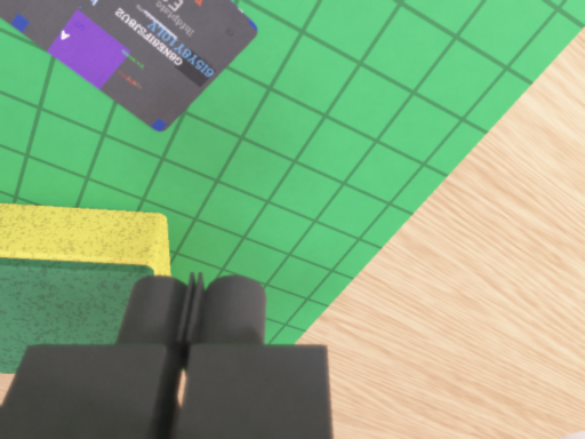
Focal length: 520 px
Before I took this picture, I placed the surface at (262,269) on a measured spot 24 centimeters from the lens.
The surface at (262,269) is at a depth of 24 centimeters.
